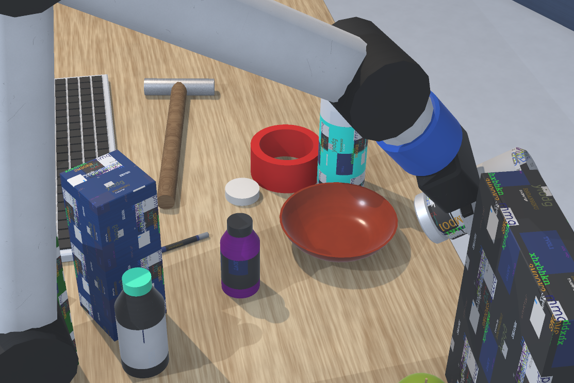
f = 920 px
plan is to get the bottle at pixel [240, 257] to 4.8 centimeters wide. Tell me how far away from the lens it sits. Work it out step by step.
Actual size ≈ 4.6 cm
Edges: (220, 255), (259, 255)
Size in the image = 259 − 220 = 39 px
Depth = focal length × actual size ÷ size in the image = 920 × 4.6 ÷ 39 = 108.5 cm
